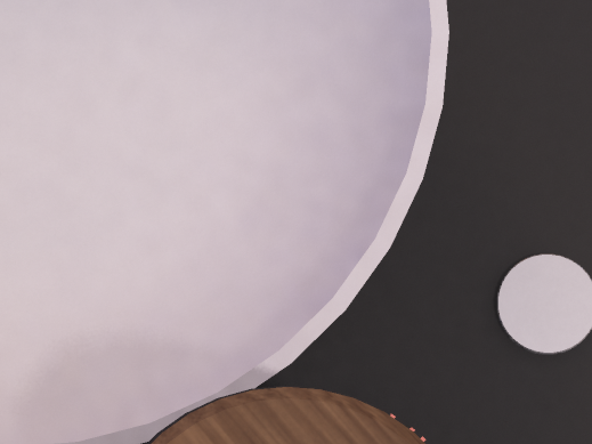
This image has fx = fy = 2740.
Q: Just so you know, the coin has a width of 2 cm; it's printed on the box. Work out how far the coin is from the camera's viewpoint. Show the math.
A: Real size ~ 2.0 cm (given)
Edges: (511, 268), (582, 339)
Size in the image = sqrt((582 - 511)**2 + (339 - 268)**2) = 100 px
Distance from the camera = focal length * real size / size in the image = 2740 * 2.0 / 100 = 54.8 cm
